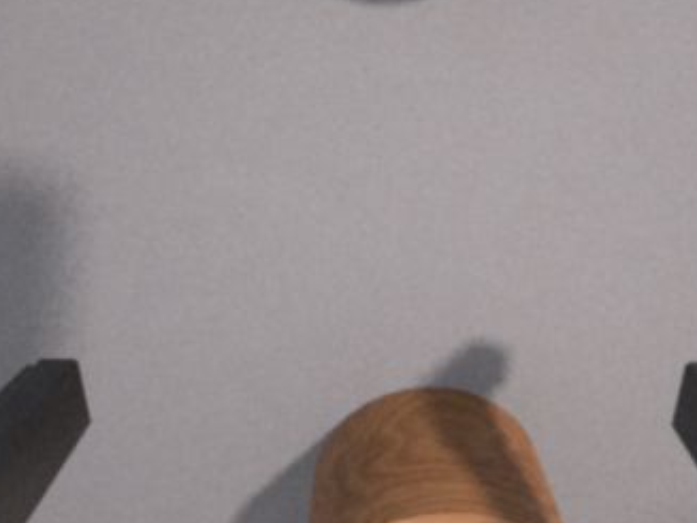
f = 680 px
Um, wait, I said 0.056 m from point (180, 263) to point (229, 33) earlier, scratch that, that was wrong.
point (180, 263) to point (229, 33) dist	0.05 m
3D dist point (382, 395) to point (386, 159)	0.058 m
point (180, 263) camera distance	0.154 m
